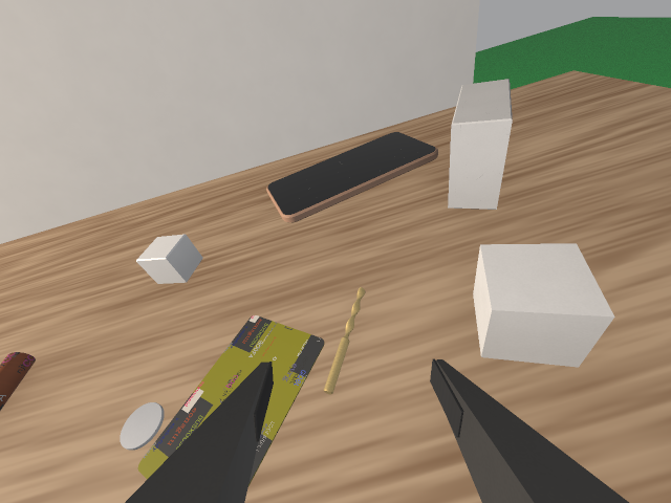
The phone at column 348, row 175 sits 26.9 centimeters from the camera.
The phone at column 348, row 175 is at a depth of 26.9 centimeters.
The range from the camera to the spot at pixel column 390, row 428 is 11.8 centimeters.
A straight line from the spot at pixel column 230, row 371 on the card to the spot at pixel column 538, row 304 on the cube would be 14.6 centimeters long.
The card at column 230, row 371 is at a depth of 15.3 centimeters.
